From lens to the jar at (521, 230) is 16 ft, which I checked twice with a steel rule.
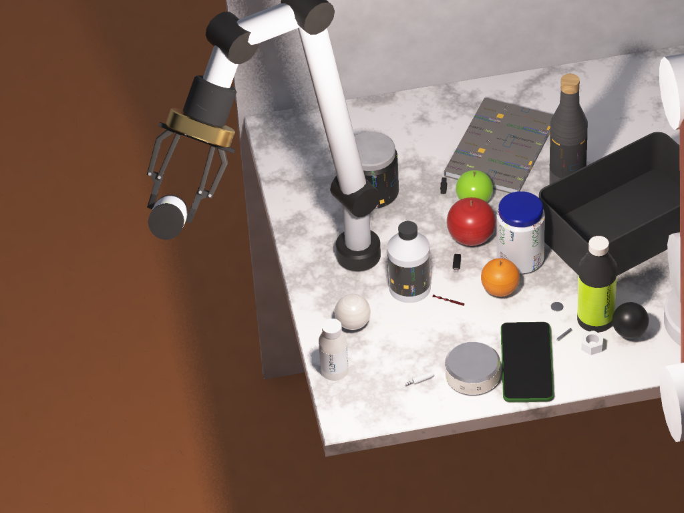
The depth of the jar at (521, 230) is 16 ft.
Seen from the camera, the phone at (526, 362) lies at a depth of 15.7 ft.
